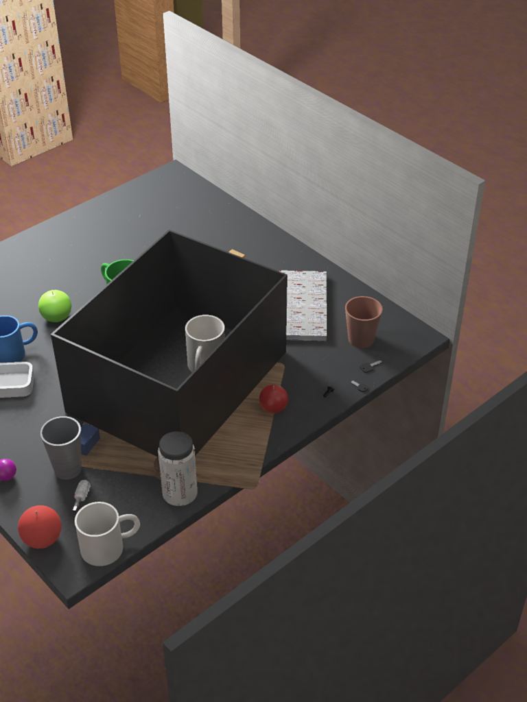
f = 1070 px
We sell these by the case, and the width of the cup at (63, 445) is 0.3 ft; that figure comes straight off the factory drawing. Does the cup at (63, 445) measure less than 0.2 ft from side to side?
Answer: no
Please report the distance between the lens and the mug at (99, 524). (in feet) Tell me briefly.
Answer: 9 ft.
